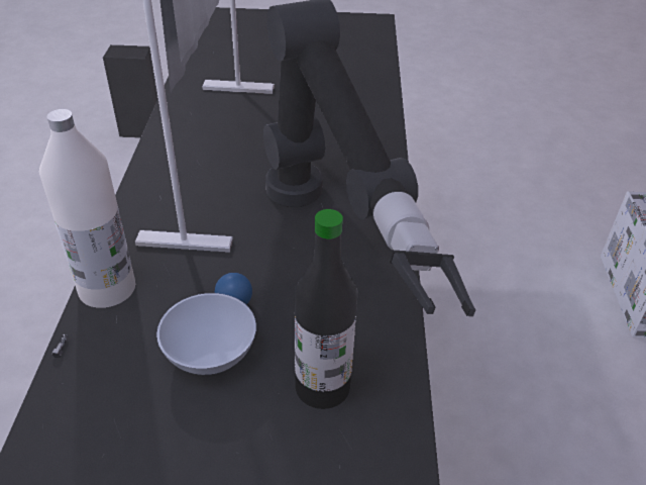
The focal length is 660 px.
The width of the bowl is 5 inches.
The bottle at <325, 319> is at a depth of 30.4 inches.
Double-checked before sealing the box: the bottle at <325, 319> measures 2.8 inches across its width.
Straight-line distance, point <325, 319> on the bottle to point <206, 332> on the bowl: 10.7 inches.
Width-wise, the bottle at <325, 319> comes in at 2.8 inches.
